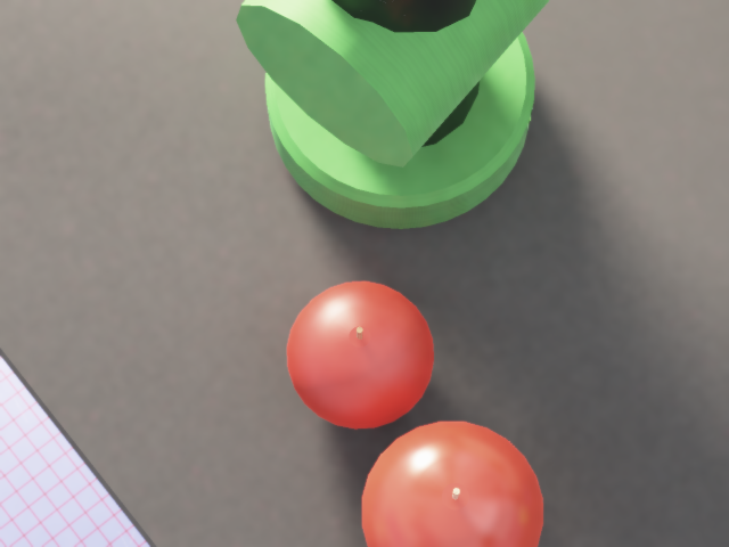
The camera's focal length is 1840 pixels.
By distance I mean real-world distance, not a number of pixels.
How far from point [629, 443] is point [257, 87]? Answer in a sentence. The segment joining point [257, 87] and point [629, 443] has a length of 9 in.
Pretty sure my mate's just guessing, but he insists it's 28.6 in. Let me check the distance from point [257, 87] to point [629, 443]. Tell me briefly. The Euclidean distance from point [257, 87] to point [629, 443] measures 9 in.
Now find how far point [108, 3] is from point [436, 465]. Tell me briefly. The Euclidean distance from point [436, 465] to point [108, 3] measures 11 in.
